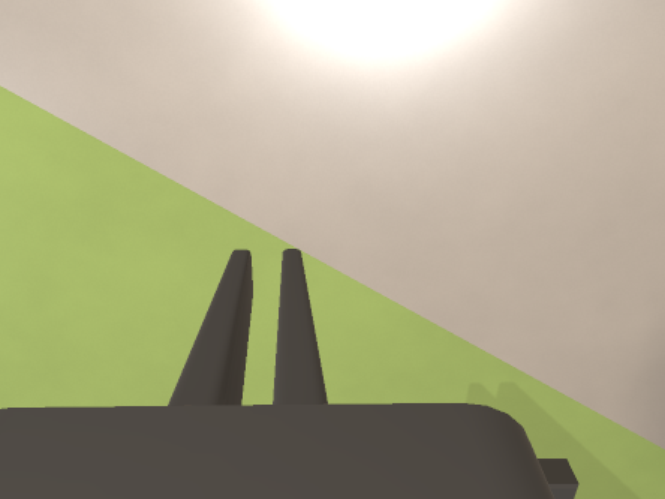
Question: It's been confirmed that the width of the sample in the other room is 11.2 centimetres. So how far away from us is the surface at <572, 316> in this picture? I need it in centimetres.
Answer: 25.6

